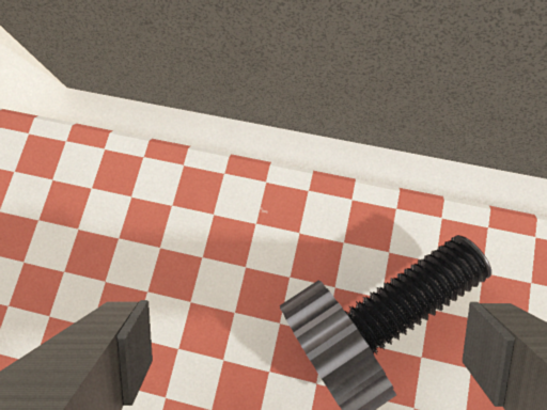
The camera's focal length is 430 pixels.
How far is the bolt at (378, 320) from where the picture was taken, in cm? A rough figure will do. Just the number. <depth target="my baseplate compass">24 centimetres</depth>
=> 12
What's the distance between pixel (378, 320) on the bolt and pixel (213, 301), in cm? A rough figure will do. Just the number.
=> 6
